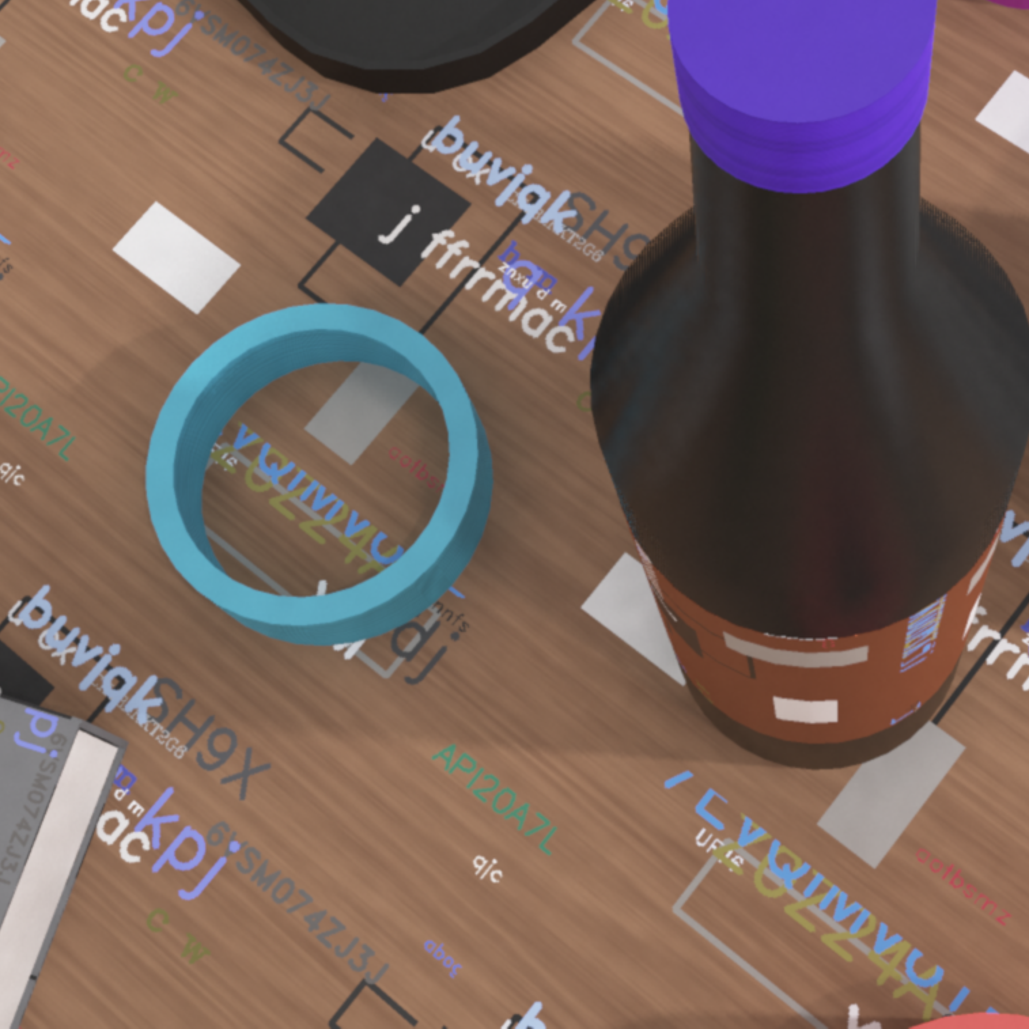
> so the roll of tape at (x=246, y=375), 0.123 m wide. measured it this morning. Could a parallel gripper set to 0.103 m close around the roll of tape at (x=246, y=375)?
nope
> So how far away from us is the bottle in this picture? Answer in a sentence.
The camera sees the bottle at a depth of 0.362 m.
